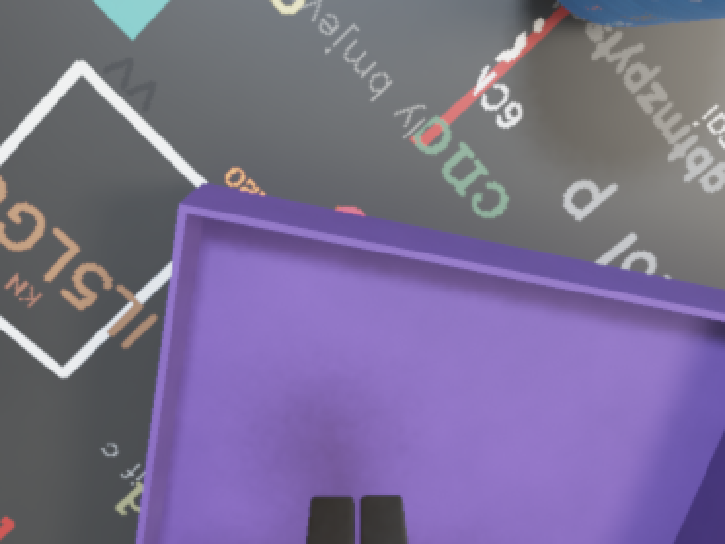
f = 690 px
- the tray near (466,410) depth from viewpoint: 0.296 m
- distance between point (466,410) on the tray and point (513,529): 0.068 m
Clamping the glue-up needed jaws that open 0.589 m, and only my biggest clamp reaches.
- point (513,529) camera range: 0.315 m
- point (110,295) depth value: 0.279 m
